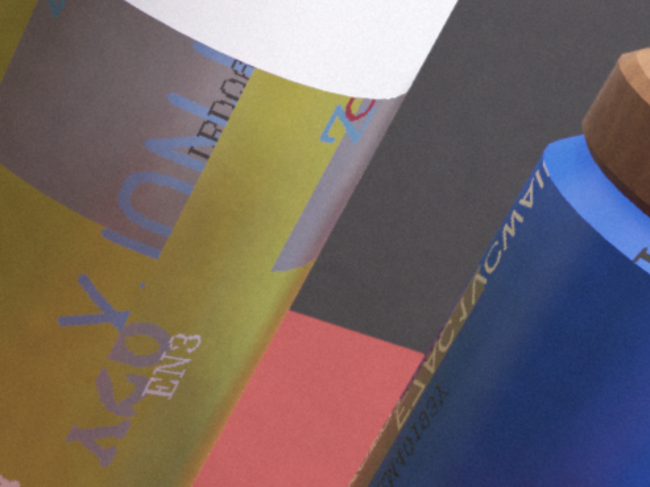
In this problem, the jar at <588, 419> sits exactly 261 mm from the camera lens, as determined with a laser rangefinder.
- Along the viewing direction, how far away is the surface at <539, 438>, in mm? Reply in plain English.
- The distance from the camera to the surface at <539, 438> is 265 mm.
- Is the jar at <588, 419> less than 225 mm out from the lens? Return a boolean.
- False
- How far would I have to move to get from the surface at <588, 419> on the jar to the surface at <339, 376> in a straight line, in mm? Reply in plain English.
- From the surface at <588, 419> on the jar to the surface at <339, 376> it is 205 mm.
